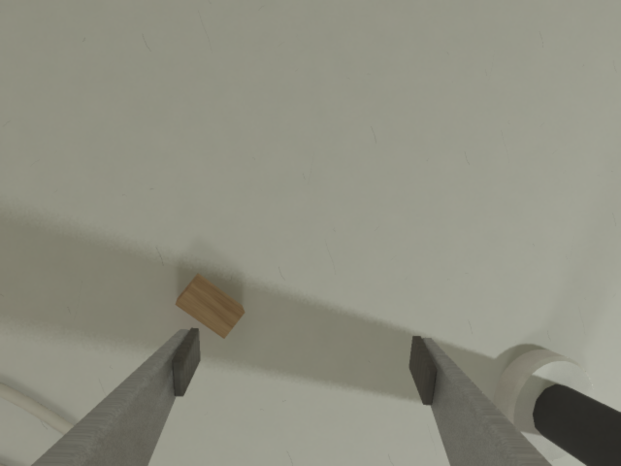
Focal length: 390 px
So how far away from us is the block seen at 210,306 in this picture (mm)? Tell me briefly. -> The block seen at 210,306 is at a depth of 247 millimeters.
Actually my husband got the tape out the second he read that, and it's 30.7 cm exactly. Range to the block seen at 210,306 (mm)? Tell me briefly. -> The distance from the camera to the block seen at 210,306 is 307 millimeters.
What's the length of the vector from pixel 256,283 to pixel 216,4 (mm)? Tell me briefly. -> Pixel 256,283 and pixel 216,4 are 236 millimeters apart.
